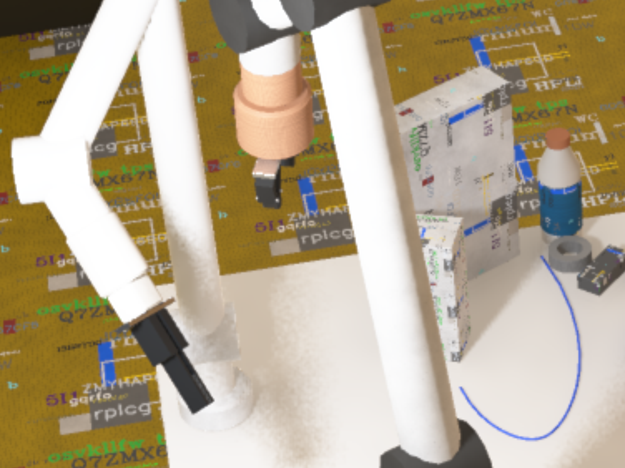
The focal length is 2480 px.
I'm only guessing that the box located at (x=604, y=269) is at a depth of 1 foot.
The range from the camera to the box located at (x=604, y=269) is 10 feet.
